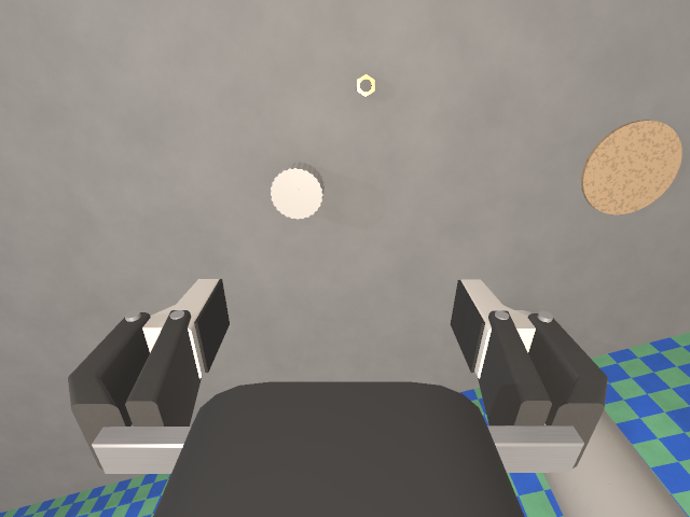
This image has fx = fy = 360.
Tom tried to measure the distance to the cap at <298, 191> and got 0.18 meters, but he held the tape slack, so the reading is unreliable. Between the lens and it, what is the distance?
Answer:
Approximately 0.349 meters.
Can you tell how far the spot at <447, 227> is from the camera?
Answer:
Approximately 0.396 meters.
